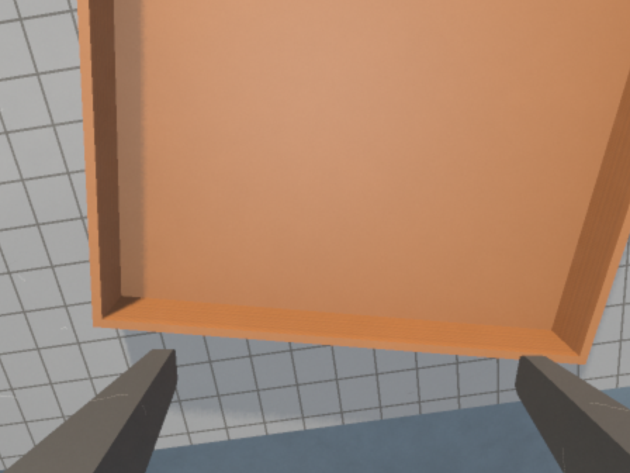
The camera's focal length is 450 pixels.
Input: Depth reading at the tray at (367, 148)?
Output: 8.9 inches
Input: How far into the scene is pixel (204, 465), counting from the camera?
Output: 42.1 inches
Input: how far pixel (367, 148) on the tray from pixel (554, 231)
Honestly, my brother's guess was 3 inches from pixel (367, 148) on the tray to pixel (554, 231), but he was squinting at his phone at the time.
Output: 4.4 inches
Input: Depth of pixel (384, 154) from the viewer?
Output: 9 inches
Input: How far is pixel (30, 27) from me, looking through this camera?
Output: 8 inches
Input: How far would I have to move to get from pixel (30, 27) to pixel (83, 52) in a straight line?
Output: 1.9 inches
